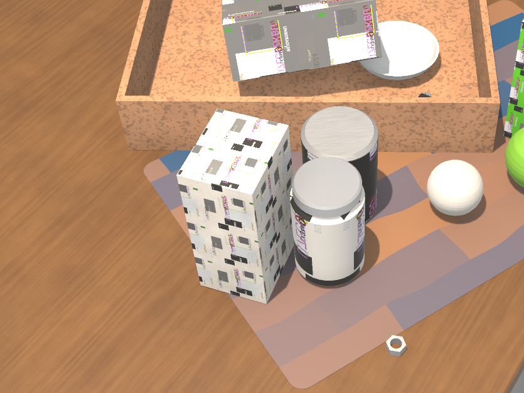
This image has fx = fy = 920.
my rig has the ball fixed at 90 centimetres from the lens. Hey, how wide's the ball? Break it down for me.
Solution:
Distance from the camera = 90.0 cm (from the question)
Edge pixels: (428, 194), (482, 181)
Span in the image = √((482 − 428)² + (194 − 181)²) = 56 px
Real span = distance from the camera × span in the image ÷ focal length = 90.0 × 56 ÷ 920 = 5.5 cm
